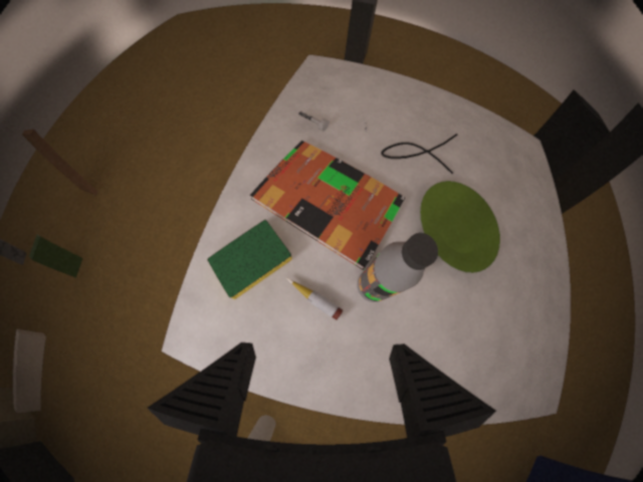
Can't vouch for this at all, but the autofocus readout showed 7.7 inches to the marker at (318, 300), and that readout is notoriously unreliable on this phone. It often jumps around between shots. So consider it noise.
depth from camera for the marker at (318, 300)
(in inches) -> 12.5 inches
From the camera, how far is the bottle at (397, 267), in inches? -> 8.5 inches
